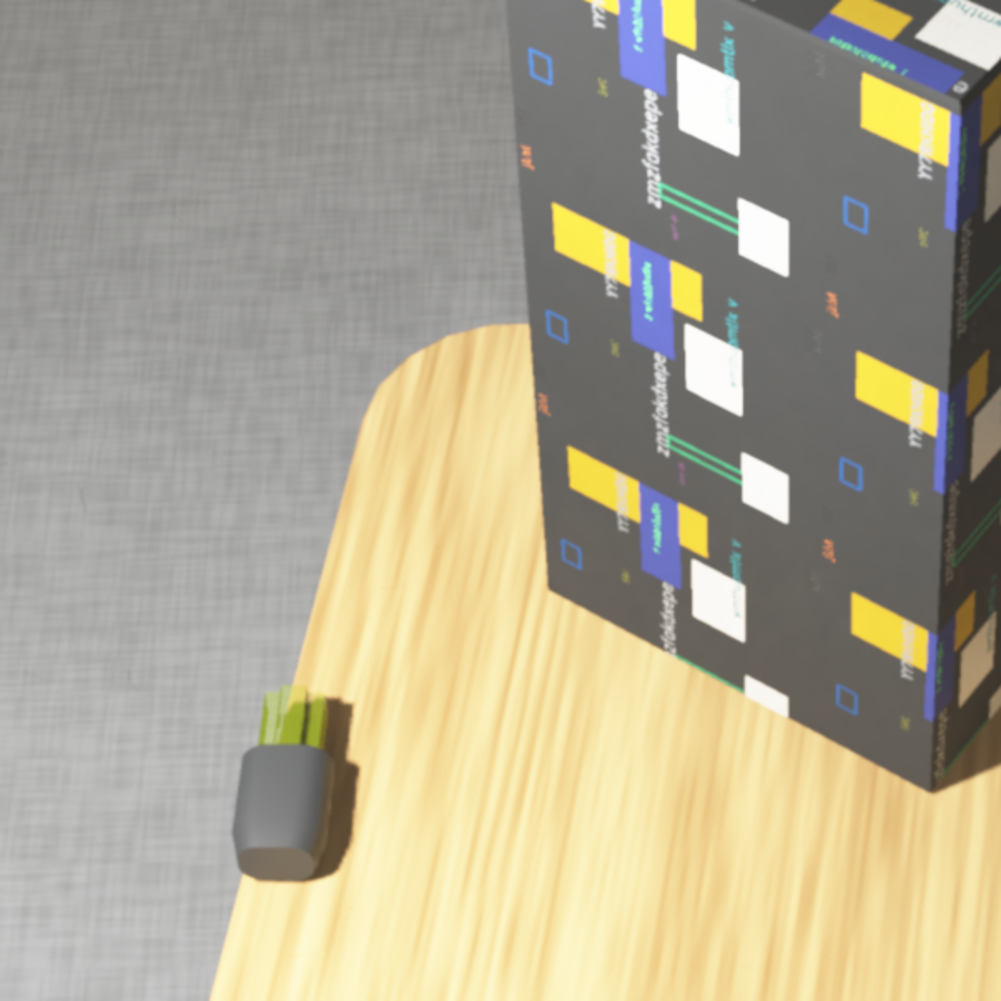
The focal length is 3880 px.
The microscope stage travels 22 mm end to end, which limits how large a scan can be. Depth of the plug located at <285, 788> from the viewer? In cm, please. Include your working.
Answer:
Physical size ≈ 1.7 cm
Opposite edges: (240, 777), (331, 788)
Apparent size = √((331 - 240)² + (788 - 777)²) = 92 px
Distance = focal length · physical size / apparent size = 3880 · 1.7 / 92 = 71.7 cm
